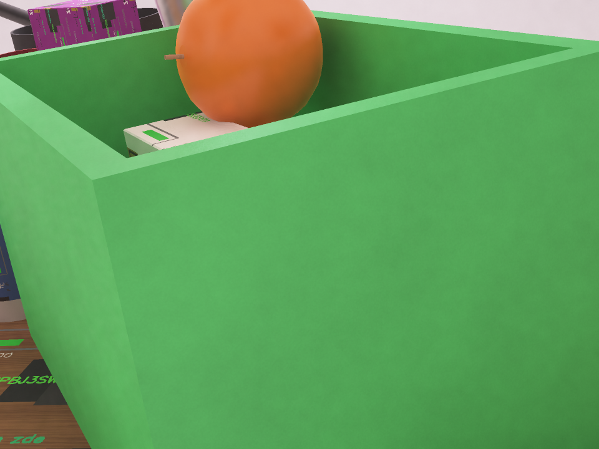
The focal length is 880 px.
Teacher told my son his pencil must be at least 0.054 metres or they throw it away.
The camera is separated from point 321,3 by 3.83 metres.
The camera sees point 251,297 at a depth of 0.272 metres.
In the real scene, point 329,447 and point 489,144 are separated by 0.118 metres, point to point.
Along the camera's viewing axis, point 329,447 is 0.301 metres out.
